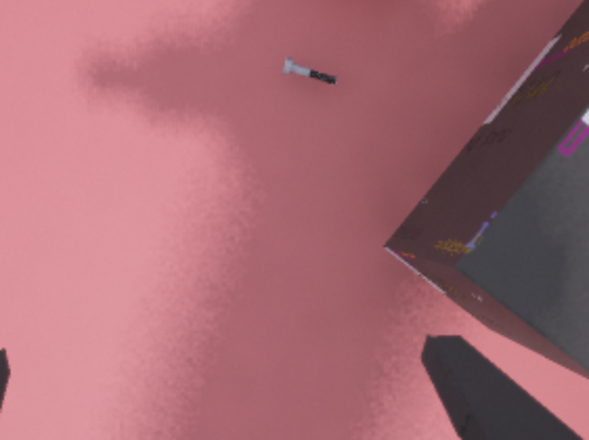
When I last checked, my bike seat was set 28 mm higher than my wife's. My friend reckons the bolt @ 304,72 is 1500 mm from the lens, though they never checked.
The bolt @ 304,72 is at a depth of 254 mm.
